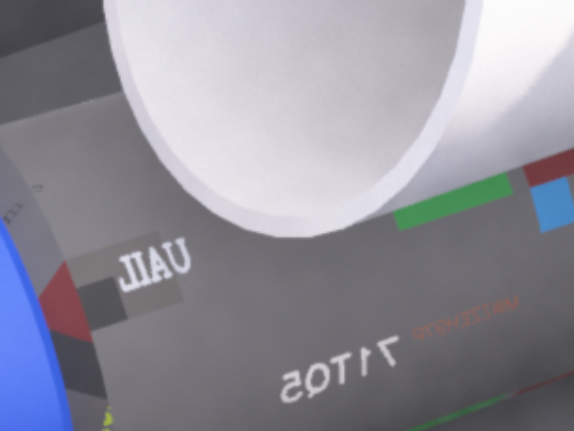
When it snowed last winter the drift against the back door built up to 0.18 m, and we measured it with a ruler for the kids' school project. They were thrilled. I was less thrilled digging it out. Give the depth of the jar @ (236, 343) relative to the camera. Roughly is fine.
0.32 m
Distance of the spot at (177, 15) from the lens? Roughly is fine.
0.31 m
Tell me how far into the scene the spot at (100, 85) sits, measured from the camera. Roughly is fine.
0.44 m
